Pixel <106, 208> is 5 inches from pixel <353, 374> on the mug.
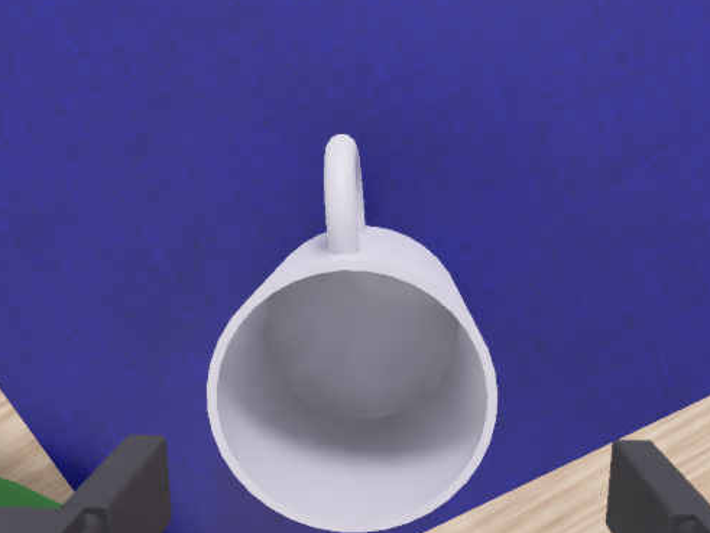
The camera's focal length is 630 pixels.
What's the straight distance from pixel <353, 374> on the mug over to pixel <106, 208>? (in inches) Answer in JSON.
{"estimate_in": 5}

